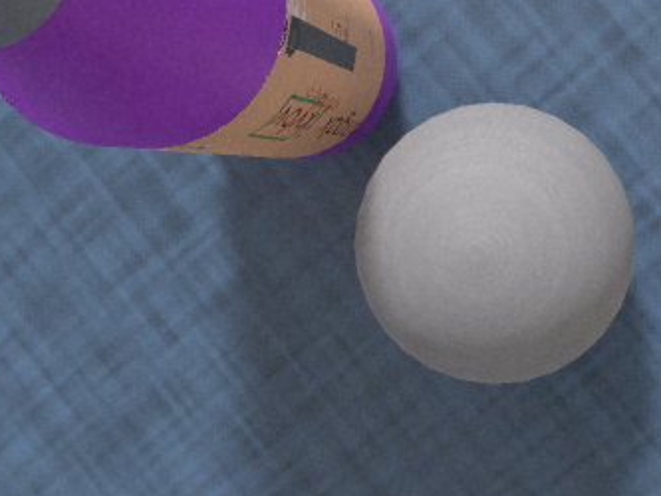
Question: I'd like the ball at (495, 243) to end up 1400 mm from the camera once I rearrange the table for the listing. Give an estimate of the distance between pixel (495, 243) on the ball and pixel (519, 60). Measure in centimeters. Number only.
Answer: 8

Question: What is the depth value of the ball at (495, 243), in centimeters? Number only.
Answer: 20.1

